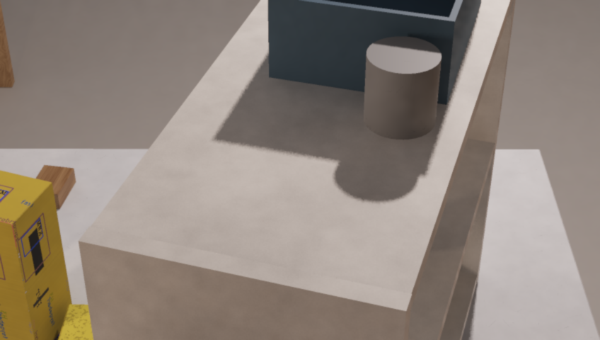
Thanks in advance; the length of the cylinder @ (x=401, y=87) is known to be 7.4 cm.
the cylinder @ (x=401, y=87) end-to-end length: 7.4 cm
